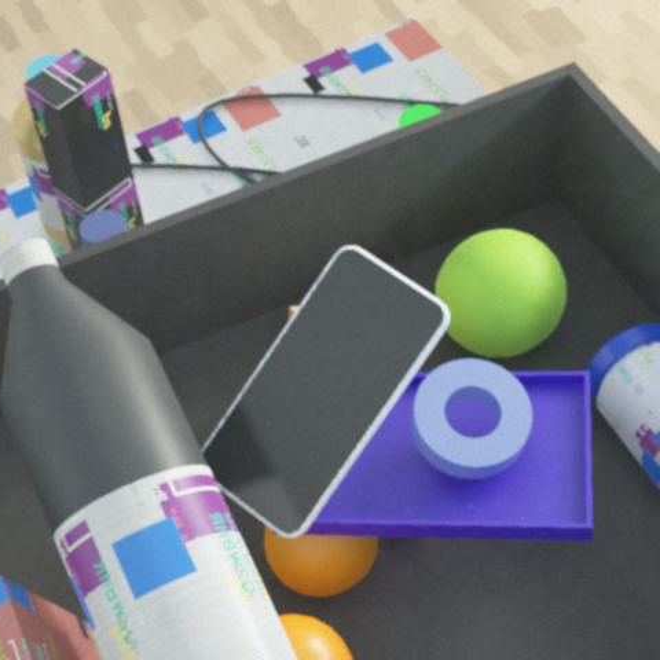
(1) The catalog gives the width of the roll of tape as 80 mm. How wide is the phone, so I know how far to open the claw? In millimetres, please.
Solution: 92 mm
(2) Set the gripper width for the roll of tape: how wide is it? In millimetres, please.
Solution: 80 mm
